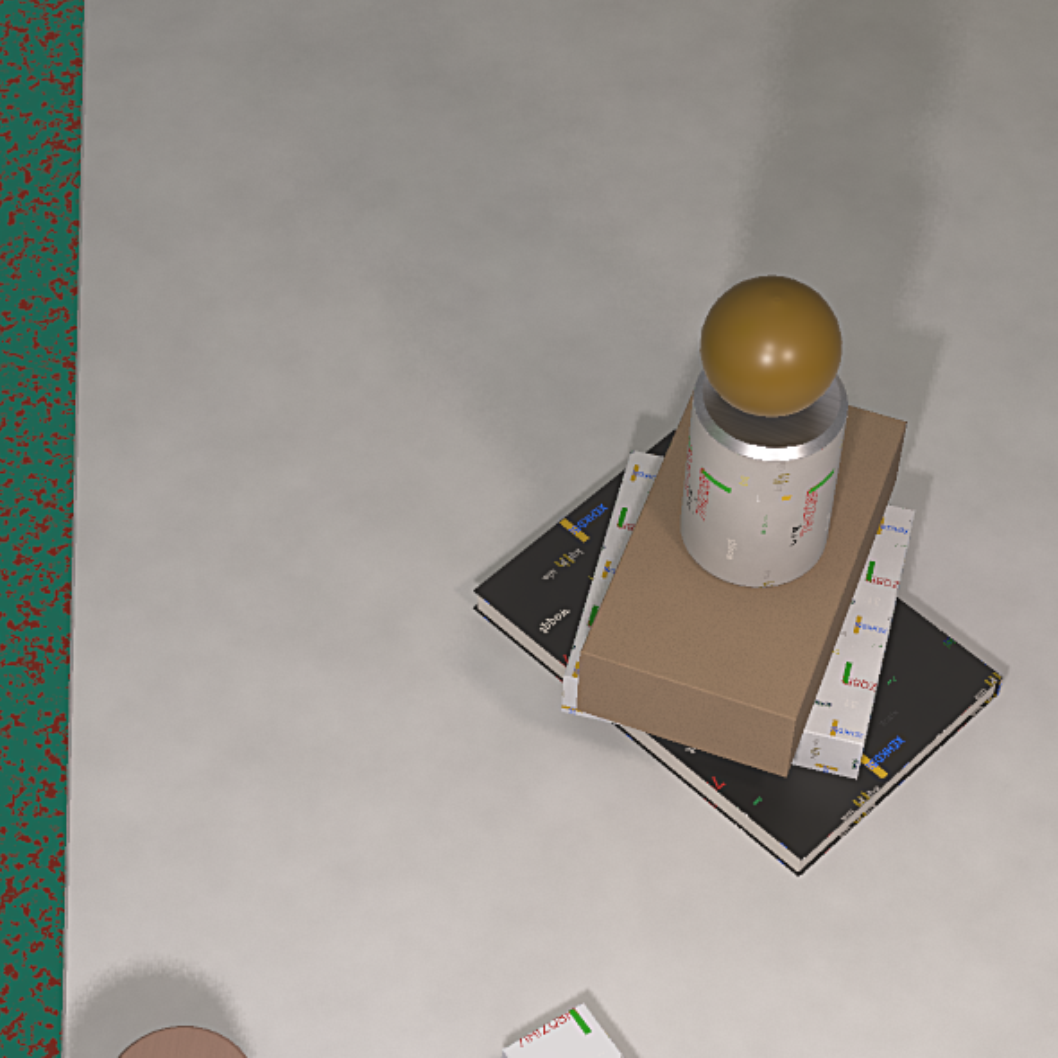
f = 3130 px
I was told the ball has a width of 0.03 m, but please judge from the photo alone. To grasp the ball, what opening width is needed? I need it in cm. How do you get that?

Distance: about 145.6 cm
Opposite edges: (700, 346), (841, 346)
Apparent span = 841 - 700 = 141 px
Real span = distance * apparent span / focal length = 145.6 * 141 / 3130 = 6.6 cm
